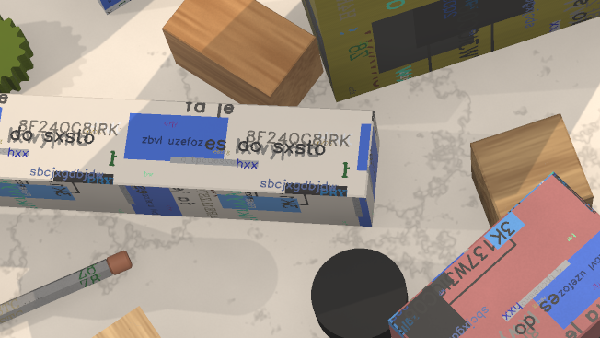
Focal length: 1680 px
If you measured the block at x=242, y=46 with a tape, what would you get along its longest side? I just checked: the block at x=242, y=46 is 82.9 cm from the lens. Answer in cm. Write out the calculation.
Distance from the camera ≈ 82.9 cm (from the question)
Opposite edges: (178, 7), (308, 89)
Span in the image = sqrt((308 - 178)^2 + (89 - 7)^2) = 154 px
Physical span = distance from the camera * span in the image / focal length = 82.9 * 154 / 1680 = 7.6 cm
